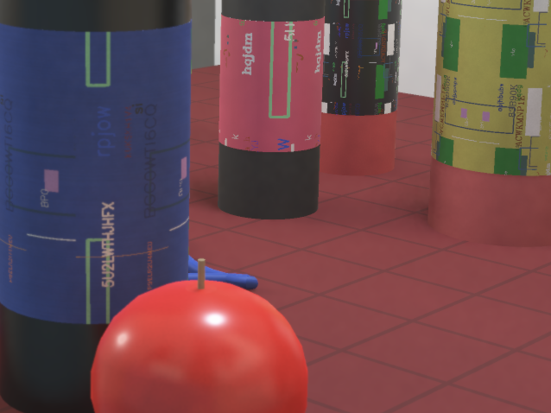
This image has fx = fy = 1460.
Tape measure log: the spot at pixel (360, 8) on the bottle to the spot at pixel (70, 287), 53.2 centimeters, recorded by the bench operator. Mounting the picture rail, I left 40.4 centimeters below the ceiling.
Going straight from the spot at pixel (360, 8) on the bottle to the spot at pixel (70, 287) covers 53.2 centimeters.
